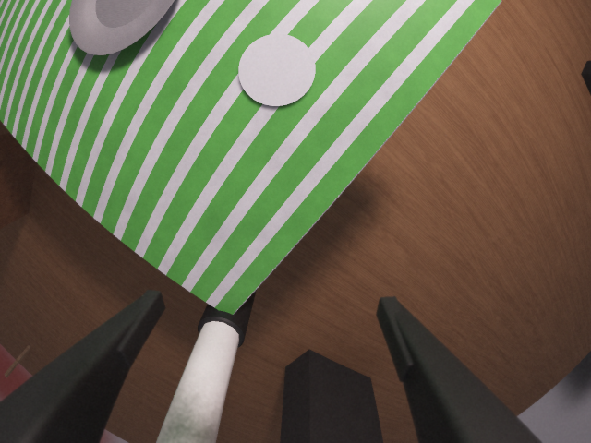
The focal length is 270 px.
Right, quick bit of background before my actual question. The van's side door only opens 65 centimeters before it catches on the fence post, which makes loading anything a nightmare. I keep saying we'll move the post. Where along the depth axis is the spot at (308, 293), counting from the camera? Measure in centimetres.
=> Relative to the camera, the spot at (308, 293) sits at a depth of 117.5 centimeters.
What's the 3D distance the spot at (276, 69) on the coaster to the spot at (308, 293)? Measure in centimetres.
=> The segment joining the spot at (276, 69) on the coaster and the spot at (308, 293) has a length of 101.3 centimeters.
